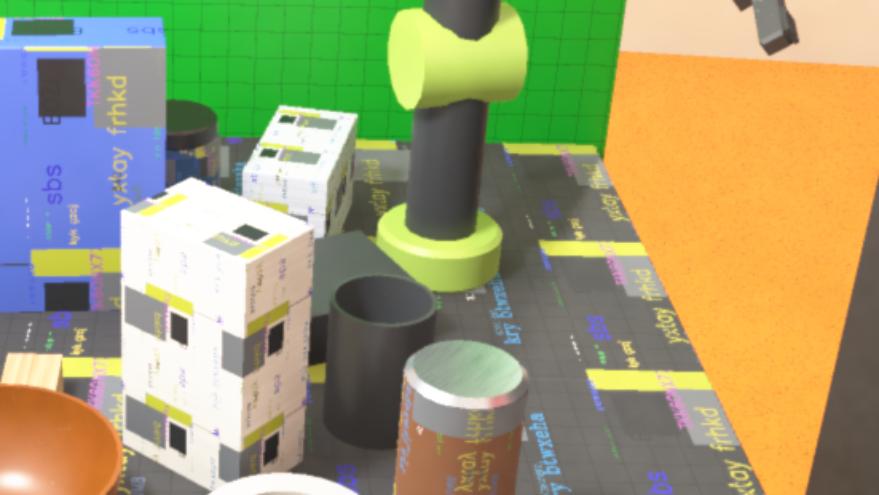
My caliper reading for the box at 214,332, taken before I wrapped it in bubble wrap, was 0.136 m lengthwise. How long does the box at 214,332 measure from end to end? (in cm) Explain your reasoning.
Physical size = 13.6 cm (your figure)
Answer: 13.6 cm
